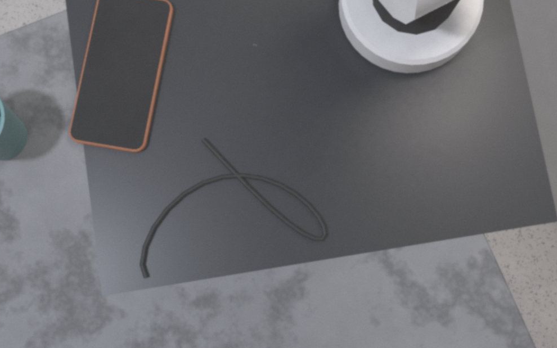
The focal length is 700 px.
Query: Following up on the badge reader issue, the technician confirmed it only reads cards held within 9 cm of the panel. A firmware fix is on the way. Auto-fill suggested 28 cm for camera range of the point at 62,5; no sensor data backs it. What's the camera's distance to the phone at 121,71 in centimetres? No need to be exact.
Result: 69 cm from the camera.
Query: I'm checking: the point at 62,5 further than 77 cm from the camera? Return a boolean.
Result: True
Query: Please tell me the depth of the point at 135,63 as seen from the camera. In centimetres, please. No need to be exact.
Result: The point at 135,63 sits about 69 cm away.
